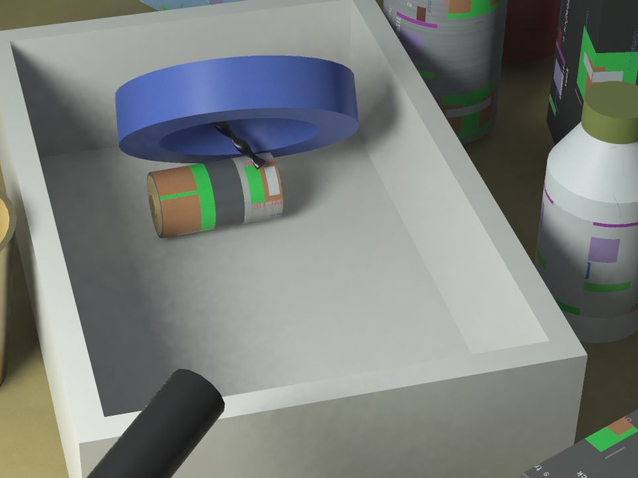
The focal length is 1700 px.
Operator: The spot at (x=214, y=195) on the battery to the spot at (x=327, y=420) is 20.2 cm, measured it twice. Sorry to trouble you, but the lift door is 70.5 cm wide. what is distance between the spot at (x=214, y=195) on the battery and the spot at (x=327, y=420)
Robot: 20.2 cm
